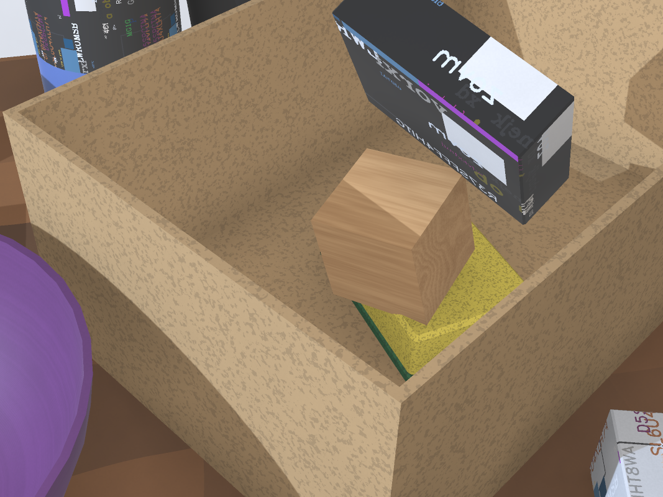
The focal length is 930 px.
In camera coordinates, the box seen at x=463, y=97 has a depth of 31.2cm.
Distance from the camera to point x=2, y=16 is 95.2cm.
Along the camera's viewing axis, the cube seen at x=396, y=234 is 36.6cm out.
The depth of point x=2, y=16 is 95.2cm.
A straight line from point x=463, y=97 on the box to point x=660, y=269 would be 13.7cm long.
